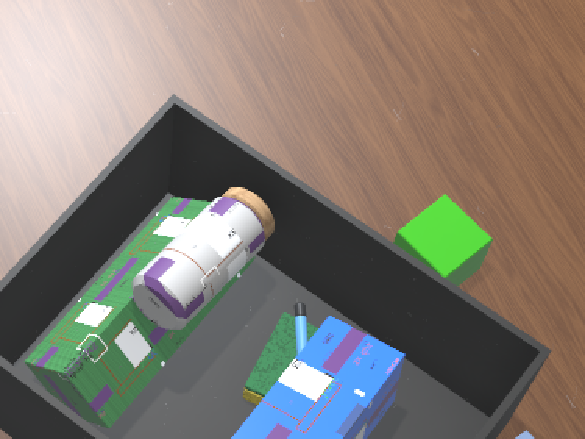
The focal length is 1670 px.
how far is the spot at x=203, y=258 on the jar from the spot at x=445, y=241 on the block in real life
0.26 m

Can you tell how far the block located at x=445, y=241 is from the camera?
1.56 m

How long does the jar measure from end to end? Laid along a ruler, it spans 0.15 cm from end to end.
About 0.15 m, going by the photo. Is 0.15 cm a typo?

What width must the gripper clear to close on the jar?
0.06 m

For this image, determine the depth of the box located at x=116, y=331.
1.49 m

